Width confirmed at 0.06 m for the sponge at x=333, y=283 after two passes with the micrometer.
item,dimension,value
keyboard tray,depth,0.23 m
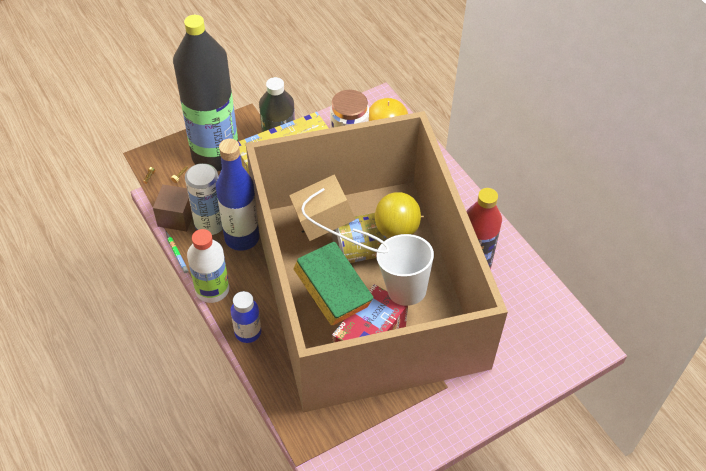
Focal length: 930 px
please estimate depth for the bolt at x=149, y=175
Roughly 1.28 m.
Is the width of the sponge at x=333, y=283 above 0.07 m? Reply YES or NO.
NO.
